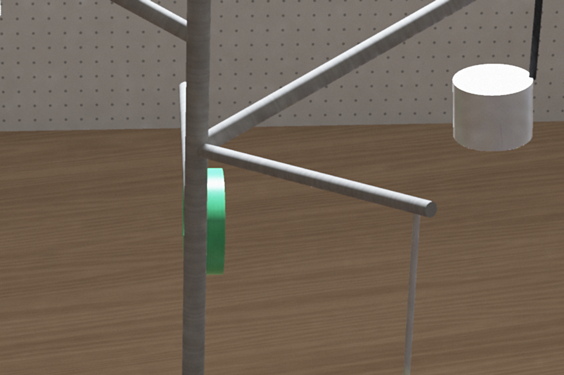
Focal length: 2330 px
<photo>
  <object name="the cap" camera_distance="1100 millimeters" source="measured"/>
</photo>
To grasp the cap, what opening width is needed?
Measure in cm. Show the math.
Depth = 110.0 cm (from the question)
Edges: (453, 108), (532, 108)
Size in pixels = 532 - 453 = 79 px
True size = depth · size in pixels / focal length = 110.0 · 79 / 2330 = 3.7 cm
